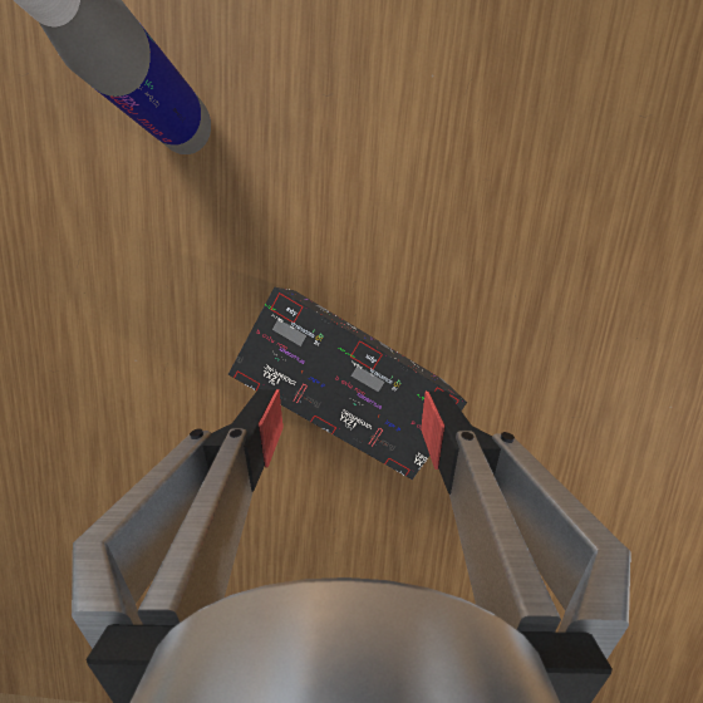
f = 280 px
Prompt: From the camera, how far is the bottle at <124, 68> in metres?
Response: 0.158

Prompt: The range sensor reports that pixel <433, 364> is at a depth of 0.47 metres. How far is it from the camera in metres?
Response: 0.47

